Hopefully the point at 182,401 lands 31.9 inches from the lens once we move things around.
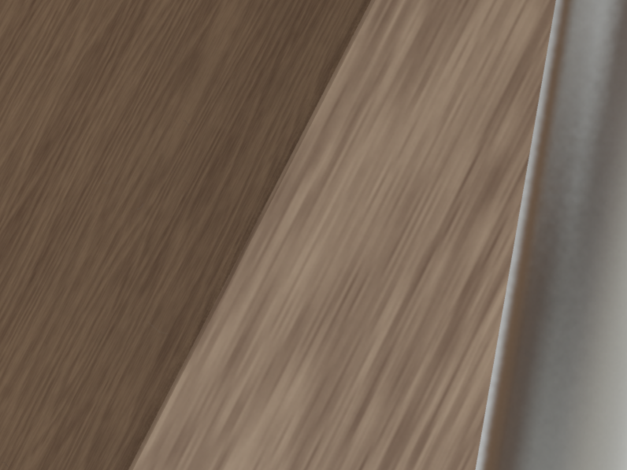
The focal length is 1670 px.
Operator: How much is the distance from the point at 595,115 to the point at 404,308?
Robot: ~18.7 inches
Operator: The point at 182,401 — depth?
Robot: I'd say 29.8 inches.
